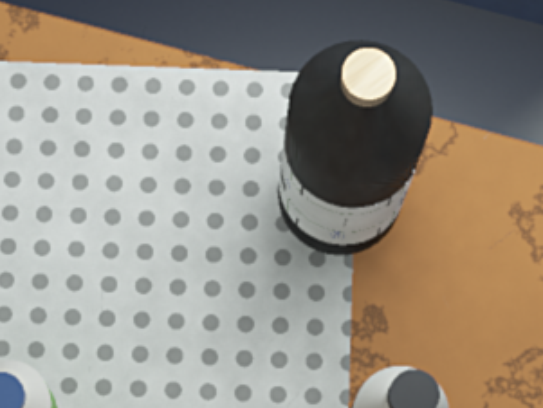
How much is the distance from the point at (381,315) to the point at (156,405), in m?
0.17 m
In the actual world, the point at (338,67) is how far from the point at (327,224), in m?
0.19 m
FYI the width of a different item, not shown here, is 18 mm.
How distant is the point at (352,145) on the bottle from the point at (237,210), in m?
0.27 m
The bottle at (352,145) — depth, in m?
1.25 m
